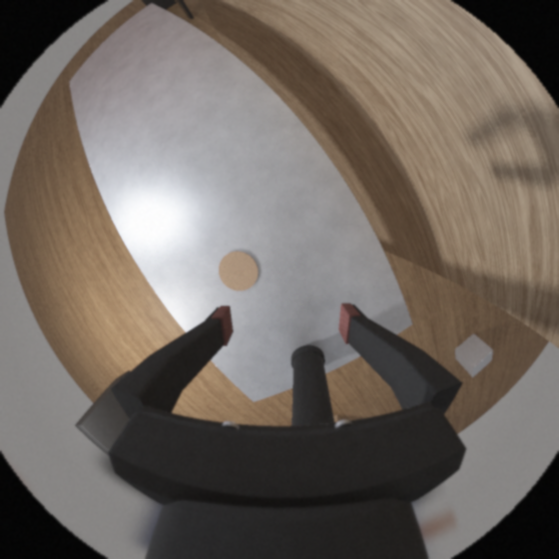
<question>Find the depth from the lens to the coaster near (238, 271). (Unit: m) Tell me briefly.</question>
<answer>The coaster near (238, 271) sits about 0.446 metres away.</answer>
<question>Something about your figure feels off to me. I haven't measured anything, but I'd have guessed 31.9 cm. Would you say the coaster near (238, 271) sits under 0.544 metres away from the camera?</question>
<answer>yep</answer>
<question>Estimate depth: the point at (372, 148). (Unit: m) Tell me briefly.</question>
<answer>About 0.496 metres from the camera.</answer>
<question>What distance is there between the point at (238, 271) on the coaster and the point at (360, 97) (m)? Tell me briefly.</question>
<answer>Close to 0.556 metres.</answer>
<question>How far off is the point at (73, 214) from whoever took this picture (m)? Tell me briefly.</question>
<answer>1.163 metres.</answer>
